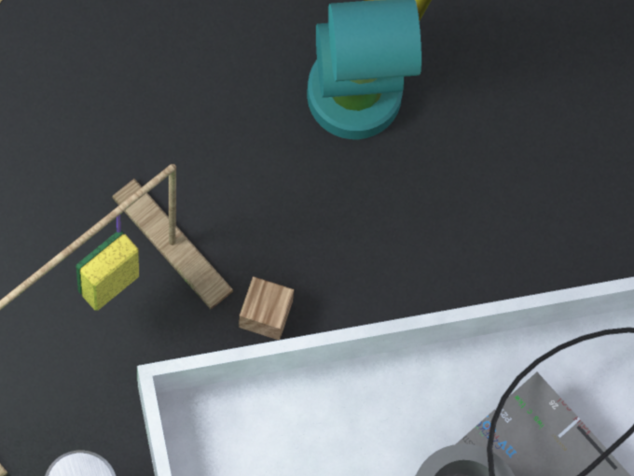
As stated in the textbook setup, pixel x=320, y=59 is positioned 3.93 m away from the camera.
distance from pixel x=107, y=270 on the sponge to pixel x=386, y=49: 0.37 m
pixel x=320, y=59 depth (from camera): 3.93 m
